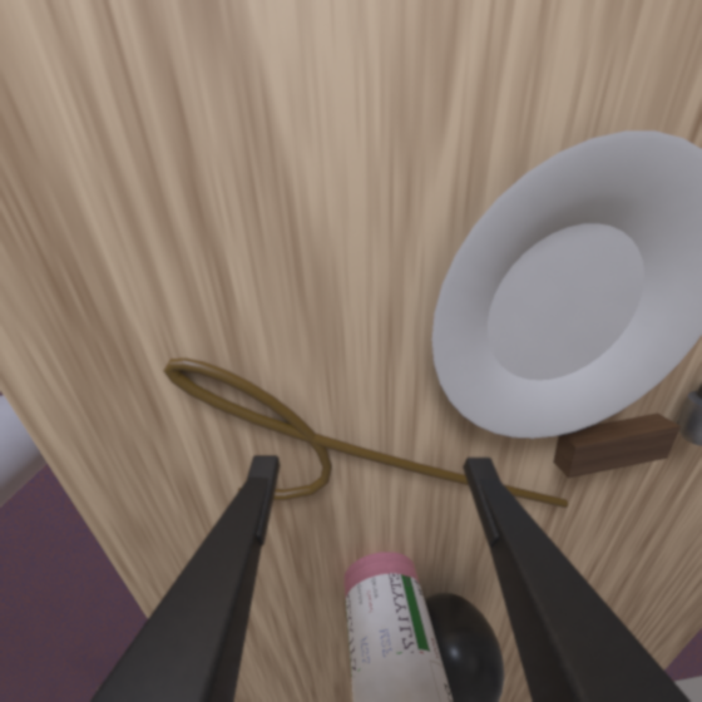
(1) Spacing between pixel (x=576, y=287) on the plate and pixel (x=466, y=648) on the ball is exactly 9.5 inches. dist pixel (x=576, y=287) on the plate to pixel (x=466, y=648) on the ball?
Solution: 9.5 inches
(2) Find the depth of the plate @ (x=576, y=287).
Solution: 5.7 inches
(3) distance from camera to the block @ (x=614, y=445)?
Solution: 7.1 inches
